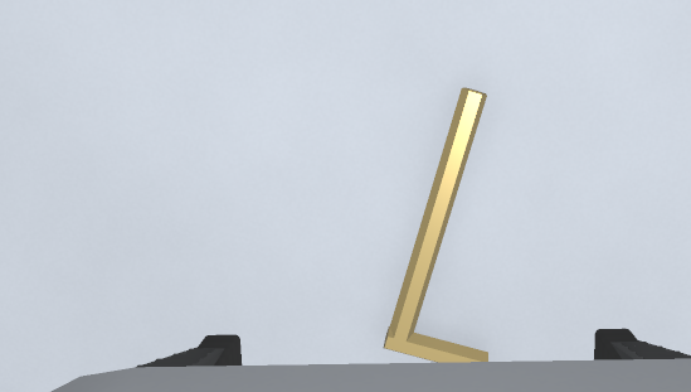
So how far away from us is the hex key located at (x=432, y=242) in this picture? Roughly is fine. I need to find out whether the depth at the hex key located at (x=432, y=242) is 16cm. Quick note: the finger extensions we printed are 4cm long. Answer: 12cm
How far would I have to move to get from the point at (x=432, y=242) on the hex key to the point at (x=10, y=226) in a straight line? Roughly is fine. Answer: 9cm
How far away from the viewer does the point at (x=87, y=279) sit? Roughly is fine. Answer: 14cm
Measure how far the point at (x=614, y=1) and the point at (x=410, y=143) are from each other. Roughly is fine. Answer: 5cm
